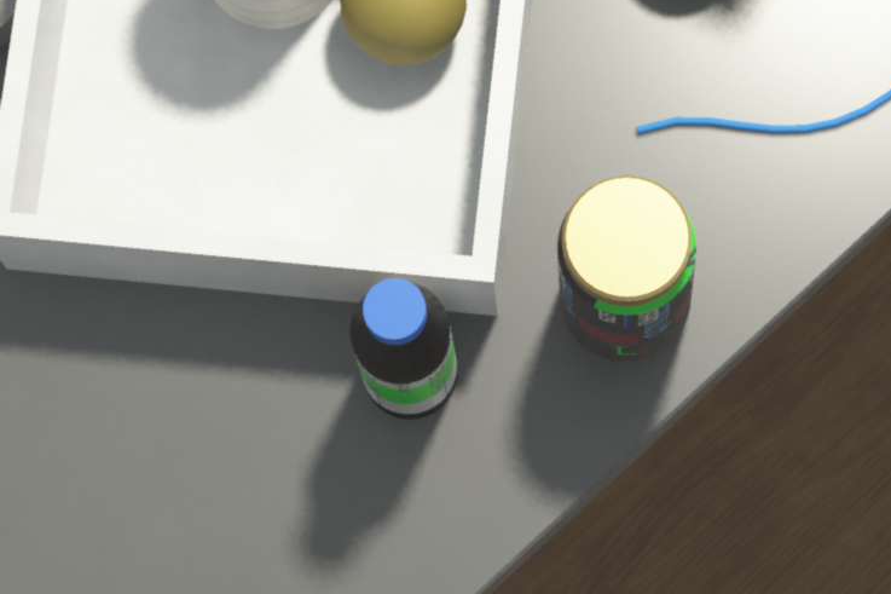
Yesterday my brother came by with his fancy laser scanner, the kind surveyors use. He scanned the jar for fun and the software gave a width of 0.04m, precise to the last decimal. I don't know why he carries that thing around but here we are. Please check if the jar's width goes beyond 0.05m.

no

